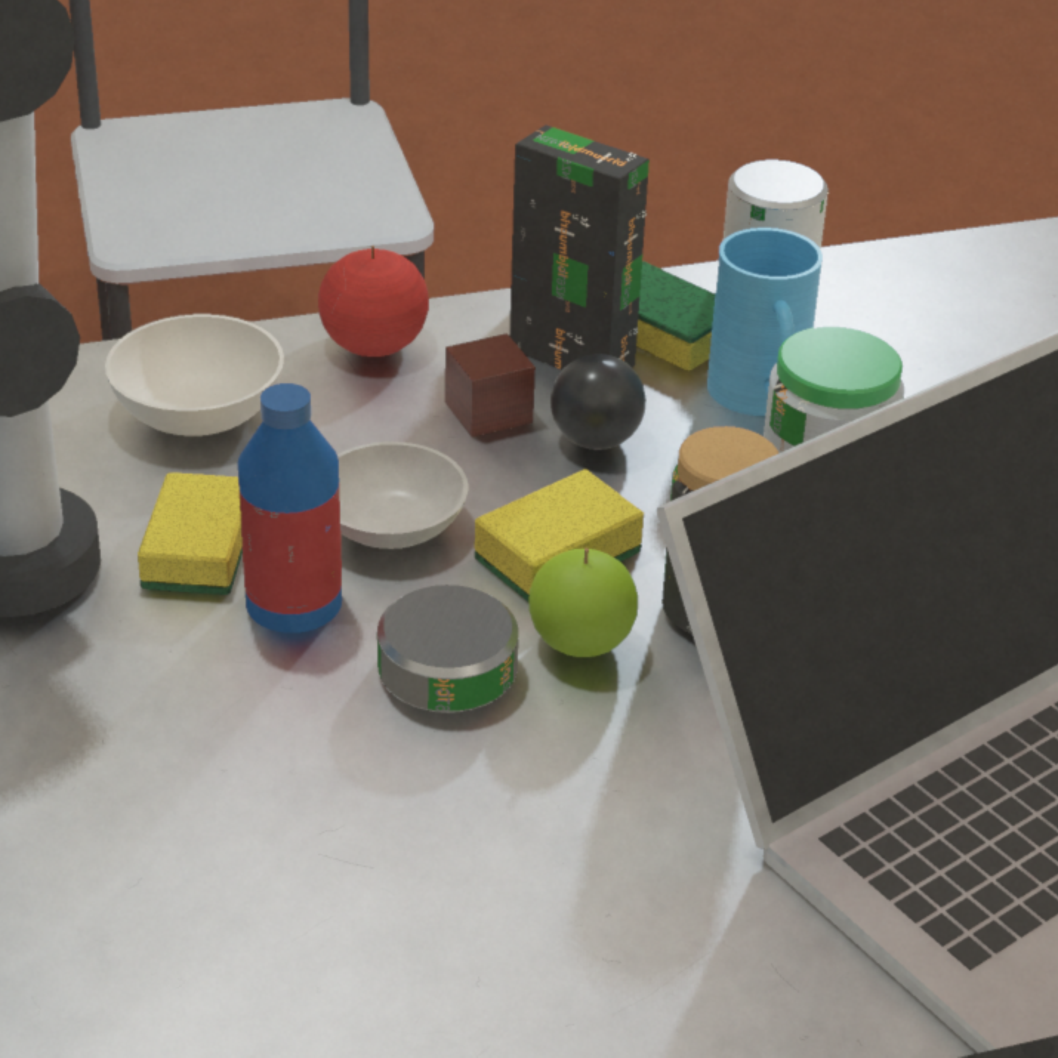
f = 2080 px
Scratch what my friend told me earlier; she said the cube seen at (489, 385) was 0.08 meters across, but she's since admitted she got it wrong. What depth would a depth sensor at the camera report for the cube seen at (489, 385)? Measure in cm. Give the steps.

Real span ~ 6.7 cm
Endpoints: (445, 394), (535, 374)
Span in the image = sqrt((535 - 445)**2 + (394 - 374)**2) = 92 px
Distance = focal length * real span / span in the image = 2080 * 6.7 / 92 = 151.5 cm
